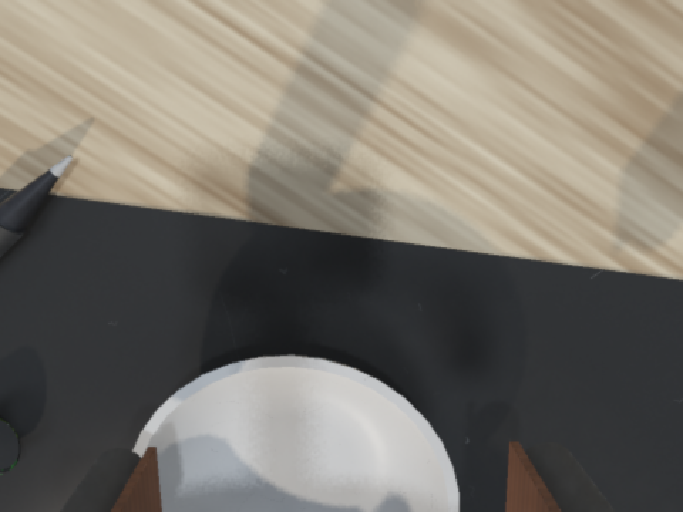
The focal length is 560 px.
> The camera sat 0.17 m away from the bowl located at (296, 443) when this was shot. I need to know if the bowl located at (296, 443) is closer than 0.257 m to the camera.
Yes
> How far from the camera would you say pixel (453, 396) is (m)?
0.17
